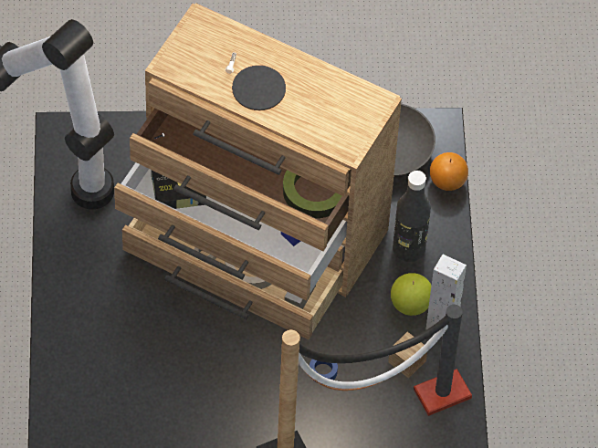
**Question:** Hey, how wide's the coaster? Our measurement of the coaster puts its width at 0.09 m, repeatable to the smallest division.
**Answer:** 0.09 m

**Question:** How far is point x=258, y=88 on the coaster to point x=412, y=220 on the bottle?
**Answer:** 0.4 m

